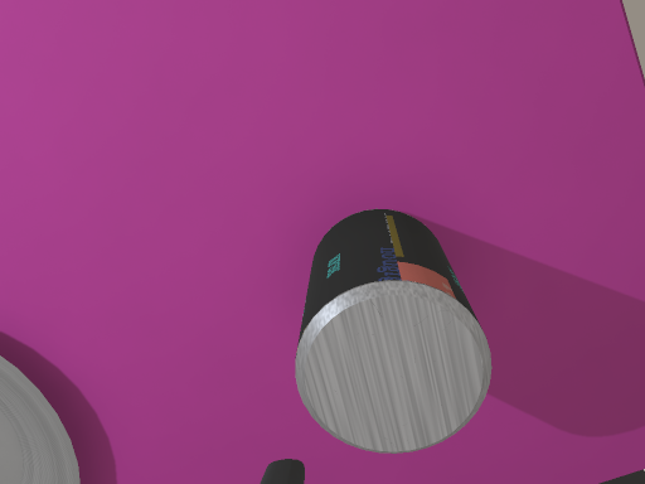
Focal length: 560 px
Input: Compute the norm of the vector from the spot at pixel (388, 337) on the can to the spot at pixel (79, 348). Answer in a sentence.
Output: Measured in 3D, the distance from the spot at pixel (388, 337) on the can to the spot at pixel (79, 348) is 21.7 cm.
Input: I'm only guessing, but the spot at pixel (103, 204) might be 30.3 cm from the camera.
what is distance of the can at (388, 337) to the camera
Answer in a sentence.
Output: The depth at the can at (388, 337) is 20.4 cm.
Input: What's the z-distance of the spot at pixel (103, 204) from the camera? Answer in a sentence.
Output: The z-distance from the camera to the spot at pixel (103, 204) is 30.8 cm.
